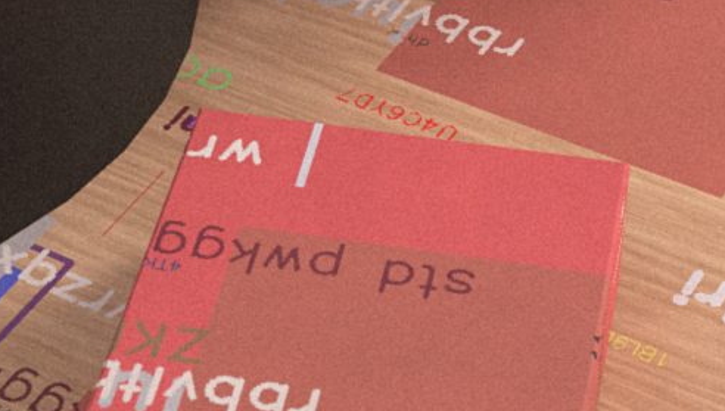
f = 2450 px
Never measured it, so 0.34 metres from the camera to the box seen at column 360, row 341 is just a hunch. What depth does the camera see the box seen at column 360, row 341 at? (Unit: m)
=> The camera sees the box seen at column 360, row 341 at a depth of 0.397 metres.
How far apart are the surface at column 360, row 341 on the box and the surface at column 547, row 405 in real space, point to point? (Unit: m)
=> The direct distance between the surface at column 360, row 341 on the box and the surface at column 547, row 405 works out to 0.033 metres.
